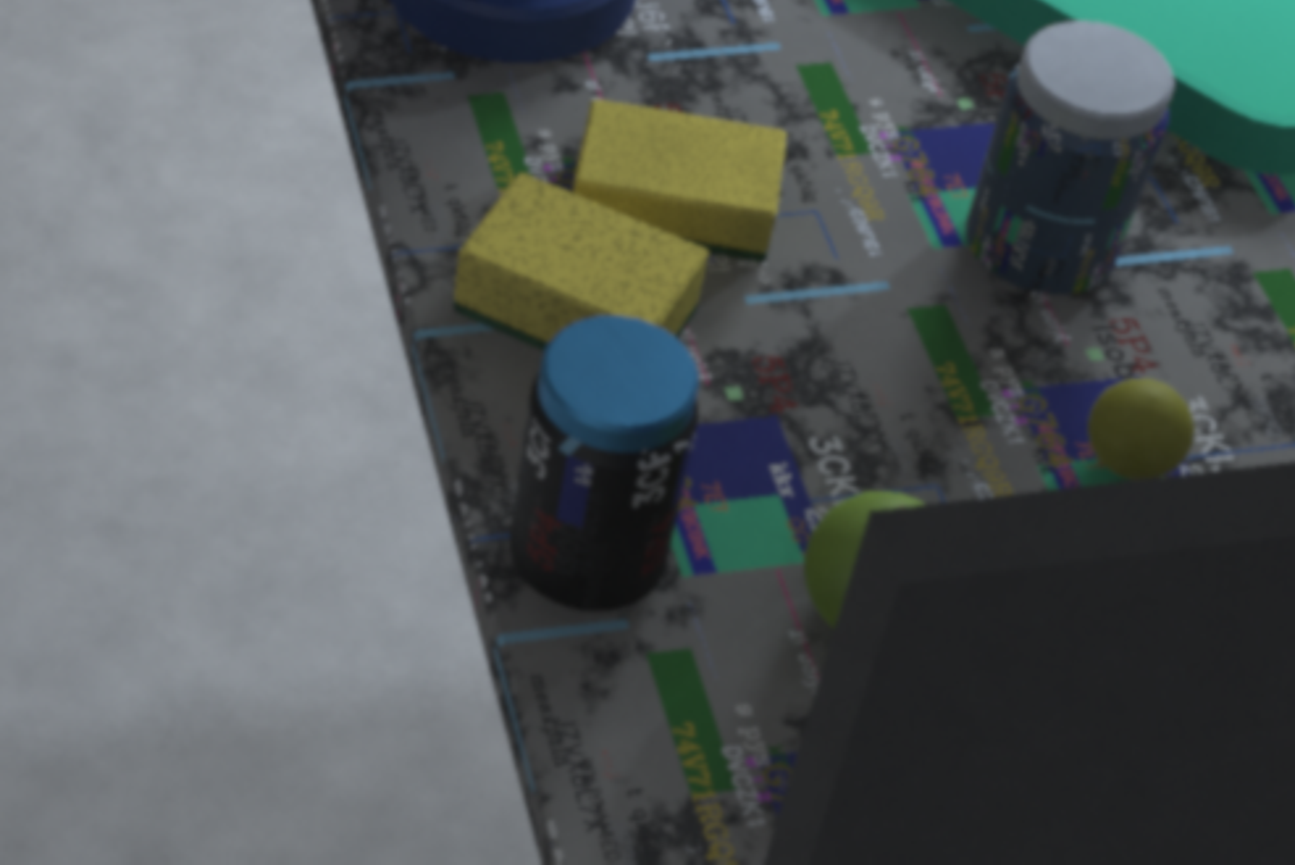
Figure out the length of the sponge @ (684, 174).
9 centimeters

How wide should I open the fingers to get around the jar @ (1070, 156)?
6.6 centimeters

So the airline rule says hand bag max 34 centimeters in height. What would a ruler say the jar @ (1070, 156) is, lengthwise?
12.2 centimeters

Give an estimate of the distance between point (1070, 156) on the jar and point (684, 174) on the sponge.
16.9 centimeters

